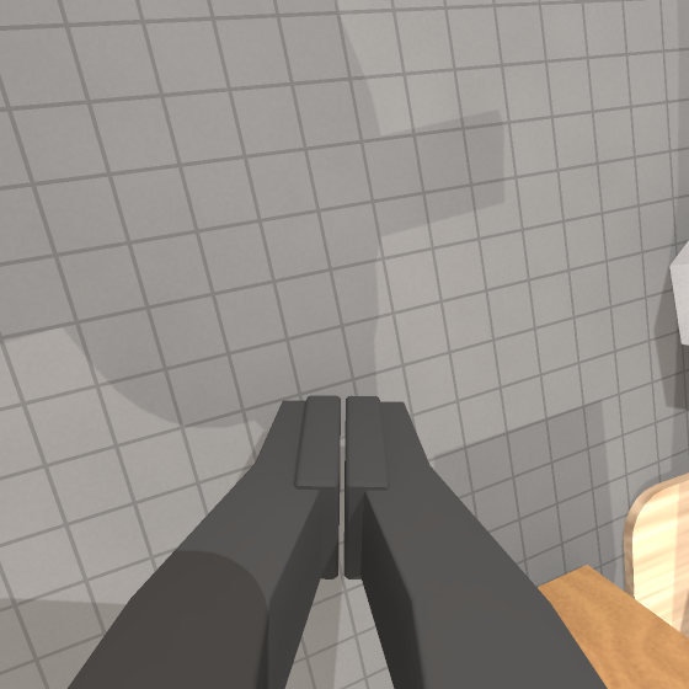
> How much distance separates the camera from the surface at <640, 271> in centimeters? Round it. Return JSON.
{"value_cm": 11}
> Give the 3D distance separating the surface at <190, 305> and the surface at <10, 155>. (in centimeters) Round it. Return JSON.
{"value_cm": 4}
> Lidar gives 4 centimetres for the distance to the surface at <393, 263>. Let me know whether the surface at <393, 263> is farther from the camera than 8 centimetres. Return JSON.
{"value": false}
